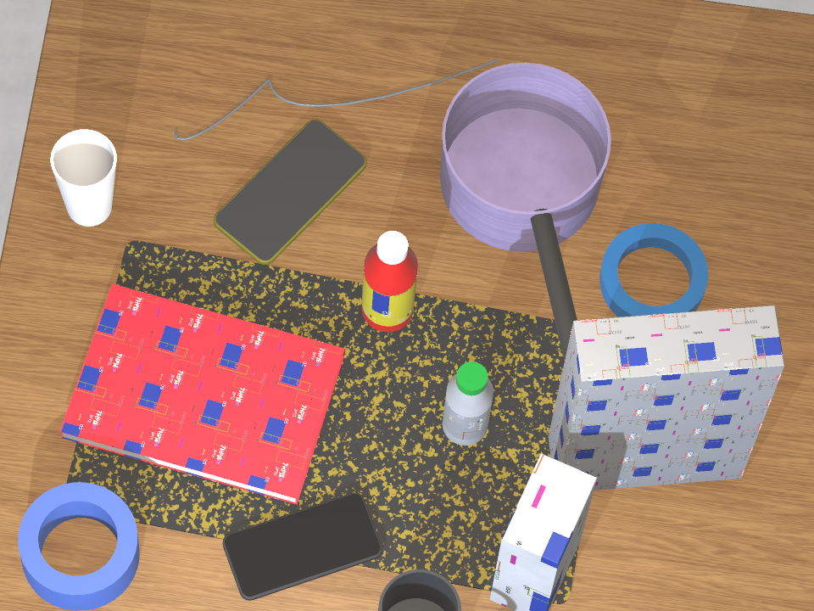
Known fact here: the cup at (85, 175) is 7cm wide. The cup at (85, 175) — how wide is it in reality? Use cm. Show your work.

True span ~ 7.0 cm (given)
There's nothing to calculate: the width is 7.0 cm.
